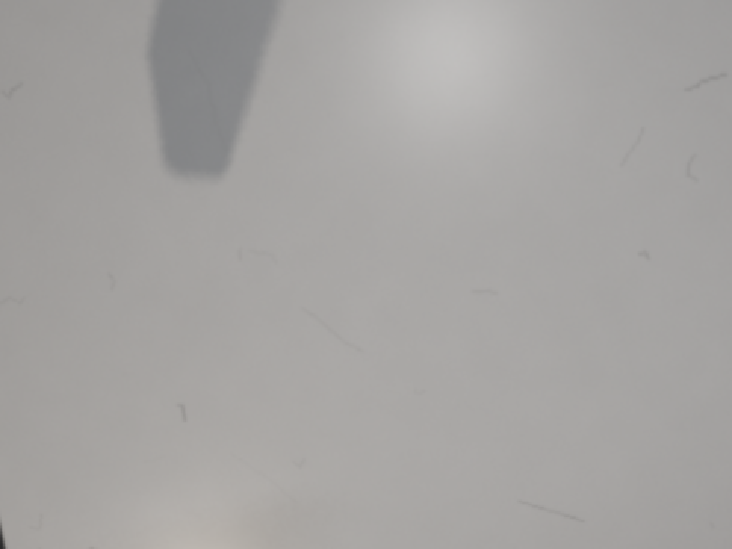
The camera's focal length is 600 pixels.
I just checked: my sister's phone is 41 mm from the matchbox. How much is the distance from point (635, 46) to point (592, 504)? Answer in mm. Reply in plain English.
A string stretched from point (635, 46) to point (592, 504) would measure 85 mm.

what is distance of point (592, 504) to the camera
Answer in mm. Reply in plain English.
Point (592, 504) has a depth from the camera of 116 mm.

